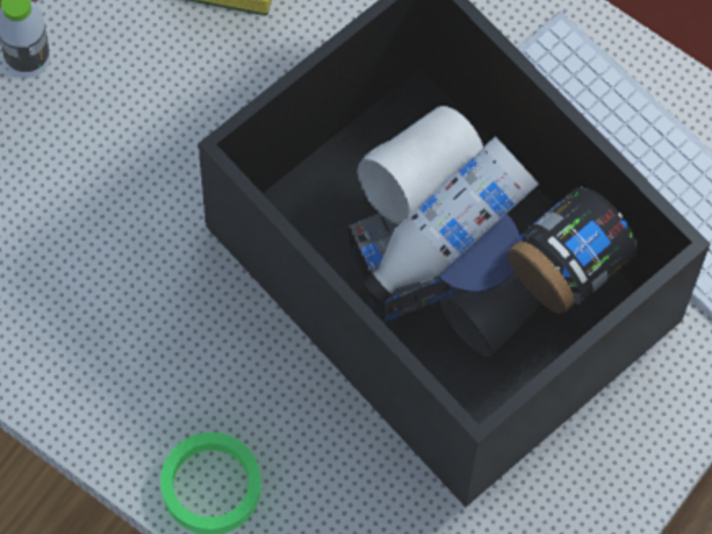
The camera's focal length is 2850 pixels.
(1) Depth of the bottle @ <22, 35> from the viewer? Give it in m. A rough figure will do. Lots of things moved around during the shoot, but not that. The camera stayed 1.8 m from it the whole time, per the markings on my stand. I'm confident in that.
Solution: 1.8 m.
